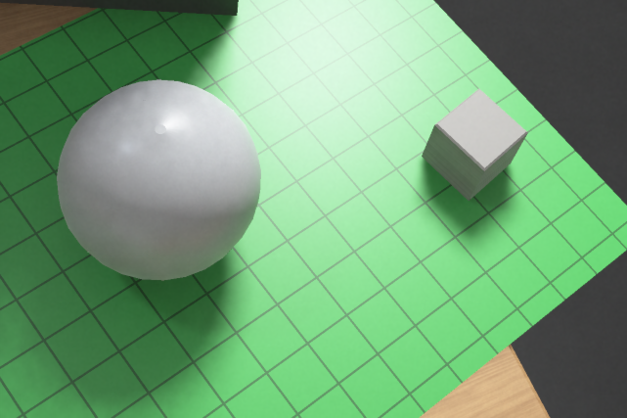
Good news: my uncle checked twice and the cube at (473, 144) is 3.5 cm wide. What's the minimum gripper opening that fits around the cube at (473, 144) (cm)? 3.5 cm
